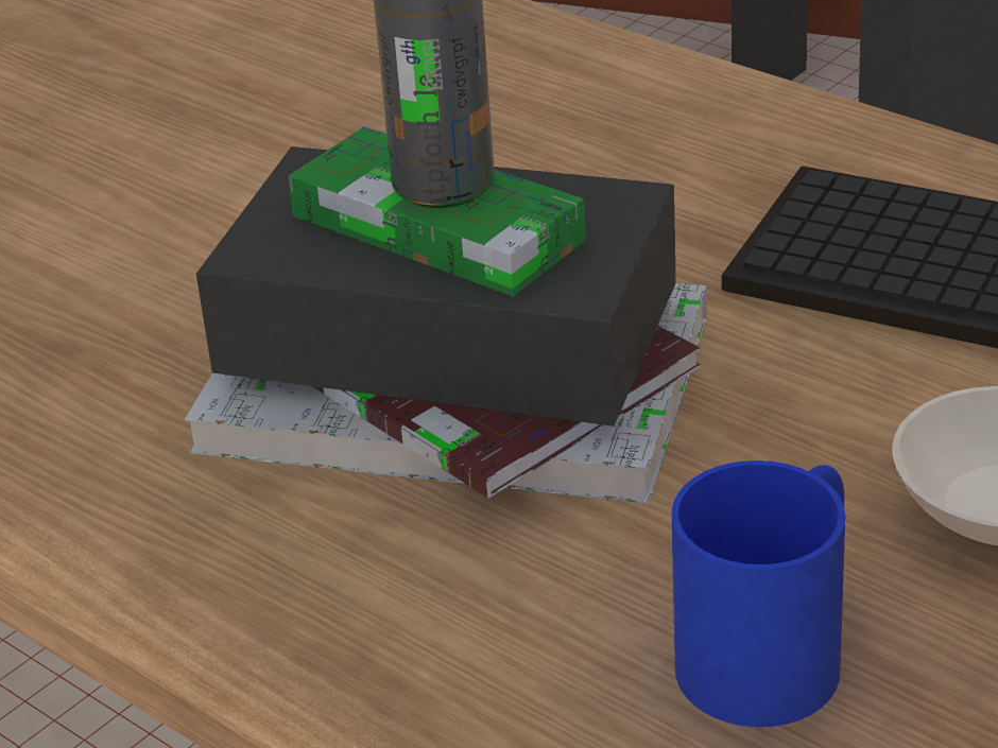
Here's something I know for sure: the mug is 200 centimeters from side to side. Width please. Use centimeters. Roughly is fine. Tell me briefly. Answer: That 200 centimeters doesn't fit this picture. I'd estimate 7 centimeters.
